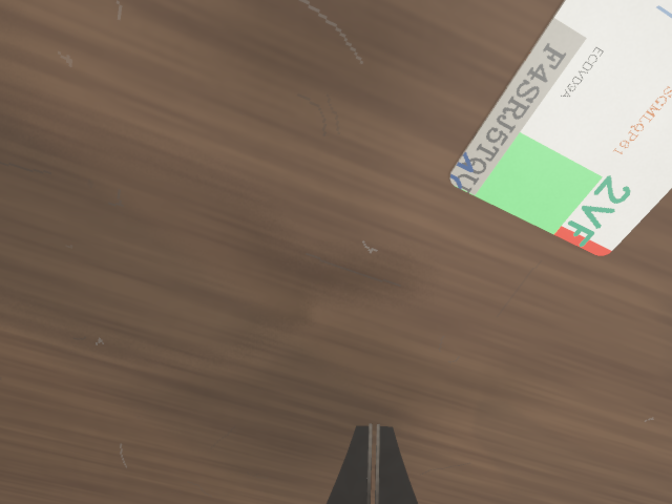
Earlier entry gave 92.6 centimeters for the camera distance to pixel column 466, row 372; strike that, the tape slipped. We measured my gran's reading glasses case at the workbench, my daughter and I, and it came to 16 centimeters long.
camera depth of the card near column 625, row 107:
12 centimeters
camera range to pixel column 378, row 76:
12.1 centimeters
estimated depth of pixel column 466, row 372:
17.5 centimeters
